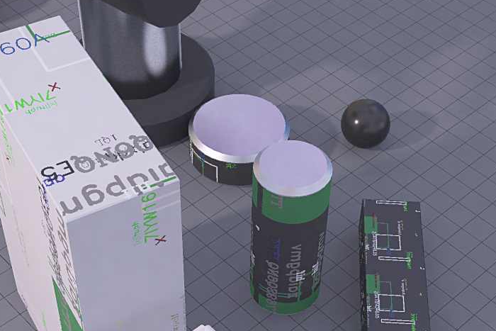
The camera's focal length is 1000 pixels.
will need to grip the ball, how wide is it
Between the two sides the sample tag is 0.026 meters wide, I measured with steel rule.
Roughly 0.041 meters.

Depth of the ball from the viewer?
Roughly 0.842 meters.

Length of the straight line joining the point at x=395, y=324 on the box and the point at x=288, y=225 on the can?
Roughly 0.107 meters.

